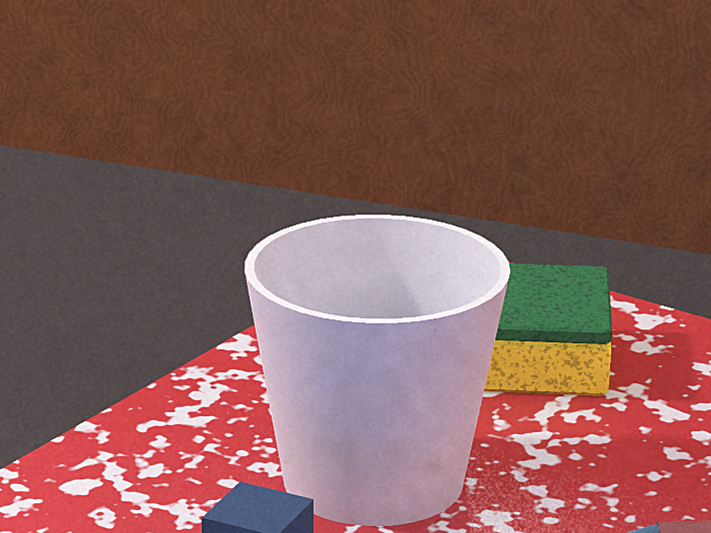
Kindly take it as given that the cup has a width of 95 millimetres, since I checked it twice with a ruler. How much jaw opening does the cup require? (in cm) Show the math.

Real size ~ 9.5 cm (given)
Answer: 9.5 cm
